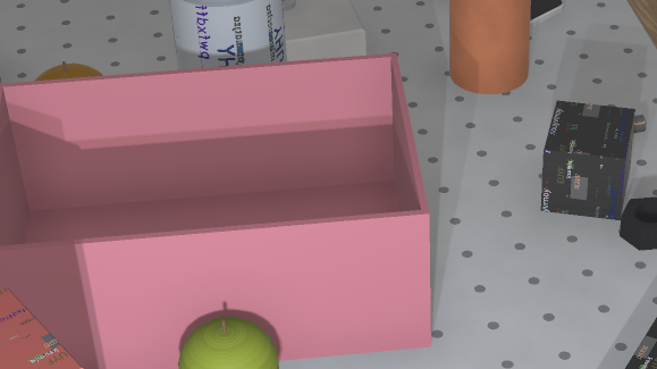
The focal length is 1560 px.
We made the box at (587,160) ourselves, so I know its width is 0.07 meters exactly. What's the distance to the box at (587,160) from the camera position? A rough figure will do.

approx. 1.27 meters

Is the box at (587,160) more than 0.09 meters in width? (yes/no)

no

